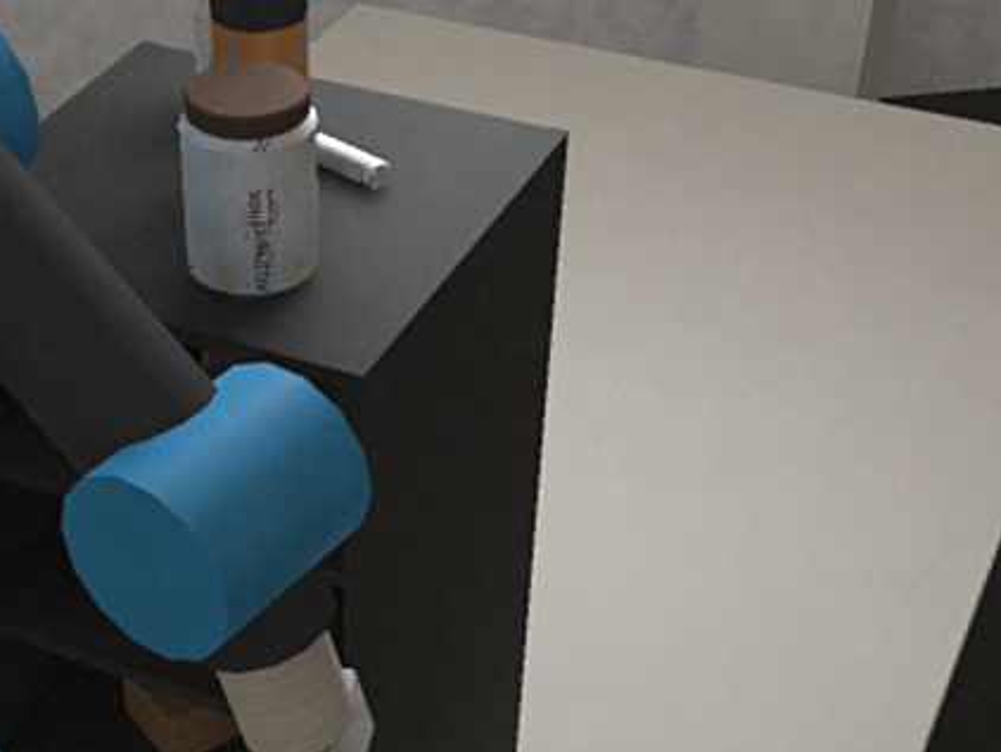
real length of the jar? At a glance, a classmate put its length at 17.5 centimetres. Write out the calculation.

Depth: about 110.8 cm
Edge pixels: (249, 62), (249, 295)
Size in the image = 295 - 62 = 233 px
Focal length: about 1920 px
True size = depth * size in the image / focal length = 110.8 * 233 / 1920 = 13.4 cm
